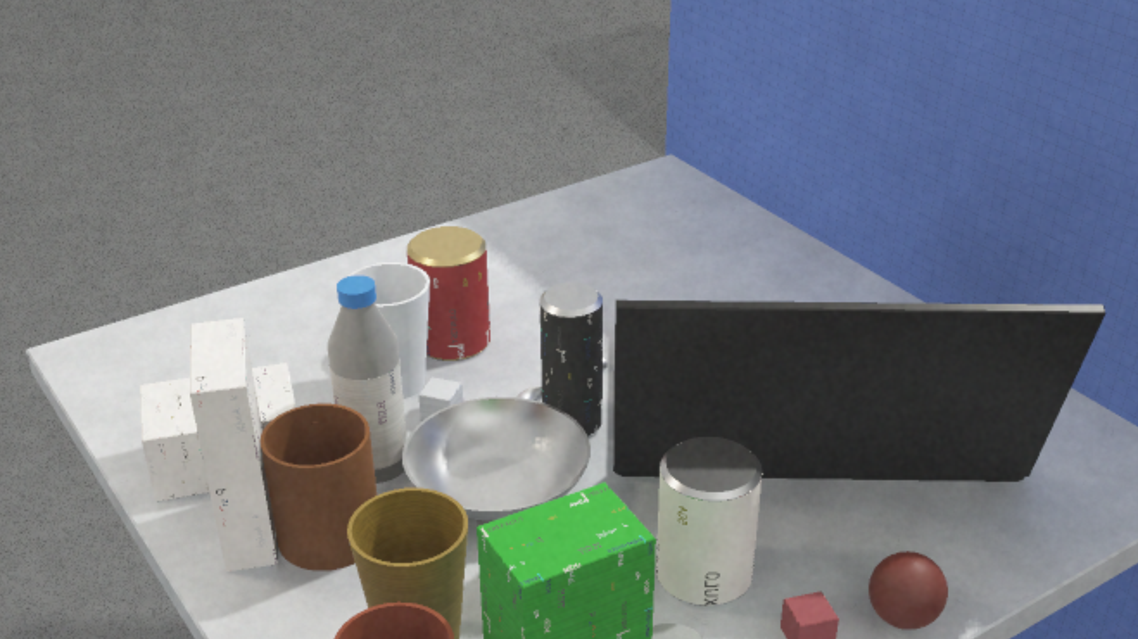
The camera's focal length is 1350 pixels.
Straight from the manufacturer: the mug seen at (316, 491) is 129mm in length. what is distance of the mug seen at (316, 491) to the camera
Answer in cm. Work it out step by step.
Actual size = 12.9 cm (your figure)
Edge pixels: (309, 404), (336, 568)
Size in pixels = √((336 − 309)² + (568 − 404)²) = 166 px
Distance from the camera = focal length × actual size ÷ size in pixels = 1350 × 12.9 ÷ 166 = 104.9 cm
